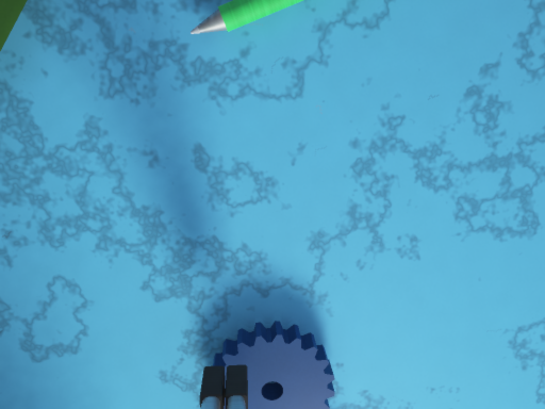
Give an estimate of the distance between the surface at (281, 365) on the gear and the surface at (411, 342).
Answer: It comes to 2.4 in.
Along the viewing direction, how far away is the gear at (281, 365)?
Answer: The gear at (281, 365) sits about 7.5 in away.
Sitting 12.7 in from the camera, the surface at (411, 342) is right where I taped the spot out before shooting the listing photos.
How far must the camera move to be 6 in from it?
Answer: That comes to 6.7 in.
